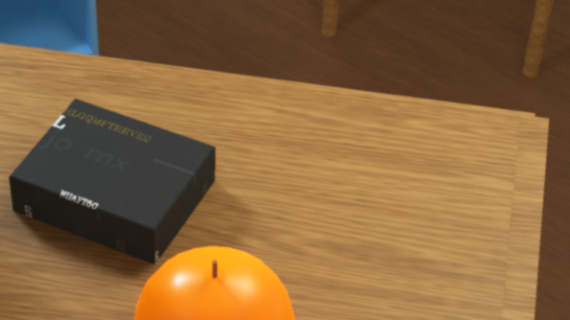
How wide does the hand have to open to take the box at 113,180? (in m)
Close to 0.094 m.
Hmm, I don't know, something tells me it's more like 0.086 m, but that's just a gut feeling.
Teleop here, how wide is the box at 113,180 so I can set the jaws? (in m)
Maybe 0.094 m.
